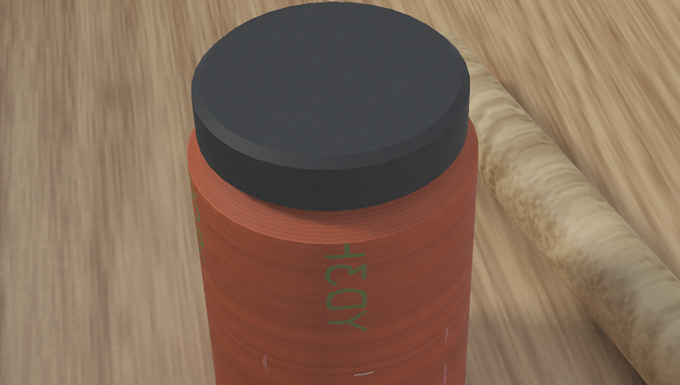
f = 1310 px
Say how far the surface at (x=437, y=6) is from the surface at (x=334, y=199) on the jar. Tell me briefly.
Roughly 25 cm.
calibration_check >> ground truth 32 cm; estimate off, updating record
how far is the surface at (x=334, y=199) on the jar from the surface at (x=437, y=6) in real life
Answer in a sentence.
No need to estimate: it's 32 cm.
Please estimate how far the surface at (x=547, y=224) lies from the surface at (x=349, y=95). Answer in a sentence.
I get 15.5 cm.
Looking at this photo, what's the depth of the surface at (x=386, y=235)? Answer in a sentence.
It's 35.1 cm away.
